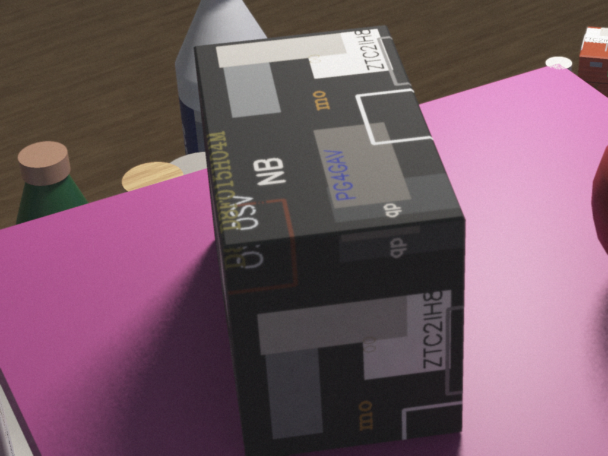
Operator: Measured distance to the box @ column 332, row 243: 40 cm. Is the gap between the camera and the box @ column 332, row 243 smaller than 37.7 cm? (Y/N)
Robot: N
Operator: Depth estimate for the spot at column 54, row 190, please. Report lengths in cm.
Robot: 94.1 cm
